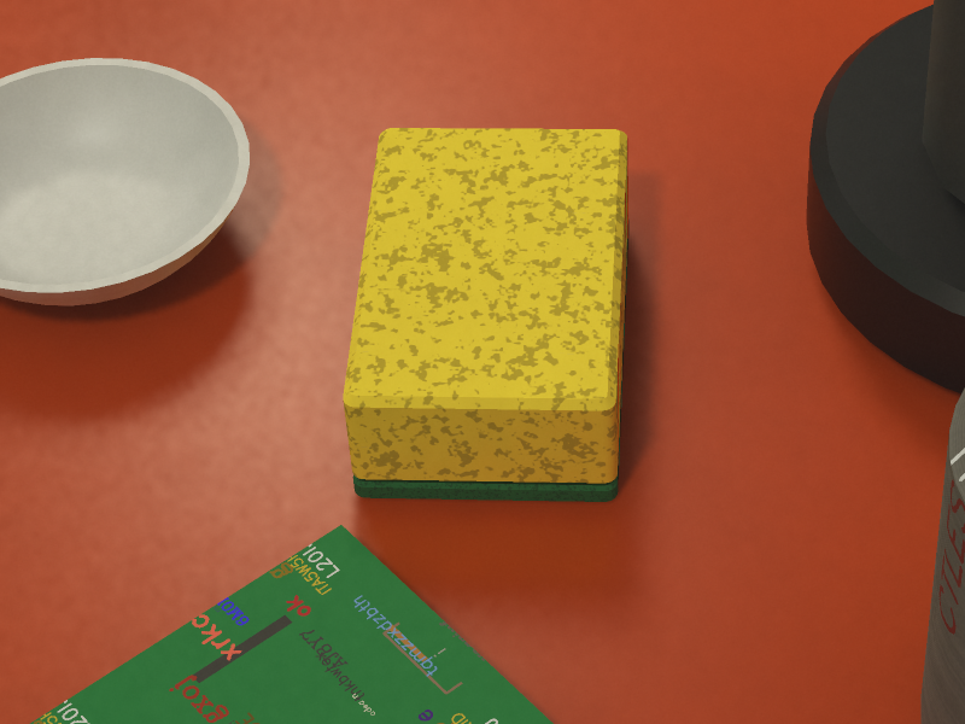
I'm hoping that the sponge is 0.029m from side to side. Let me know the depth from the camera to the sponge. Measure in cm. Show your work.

True size ≈ 6.7 cm
Edges: (355, 310), (624, 316)
Size in pixels = √((624 - 355)² + (316 - 310)²) = 269 px
Focal length ≈ 2750 px
Distance from the camera = focal length × true size / size in pixels = 2750 × 6.7 / 269 = 68.5 cm
